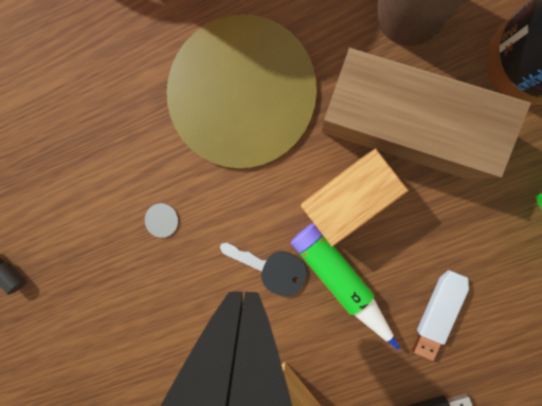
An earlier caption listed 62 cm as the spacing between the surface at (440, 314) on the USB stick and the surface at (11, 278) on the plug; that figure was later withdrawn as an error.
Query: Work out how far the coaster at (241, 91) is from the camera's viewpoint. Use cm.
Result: ~21.9 cm
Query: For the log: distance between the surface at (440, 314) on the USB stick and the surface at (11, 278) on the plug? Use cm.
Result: ~26.9 cm
